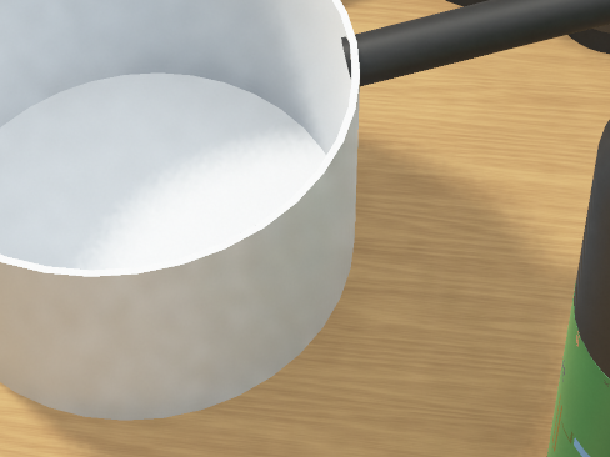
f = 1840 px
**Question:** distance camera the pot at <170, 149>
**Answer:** approximately 86.9 cm

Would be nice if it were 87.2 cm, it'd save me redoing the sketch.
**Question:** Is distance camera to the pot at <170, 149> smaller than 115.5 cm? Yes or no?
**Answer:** yes

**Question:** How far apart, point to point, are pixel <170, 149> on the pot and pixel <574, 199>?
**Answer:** approximately 19 cm

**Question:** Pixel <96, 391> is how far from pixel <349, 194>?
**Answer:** approximately 13.4 cm

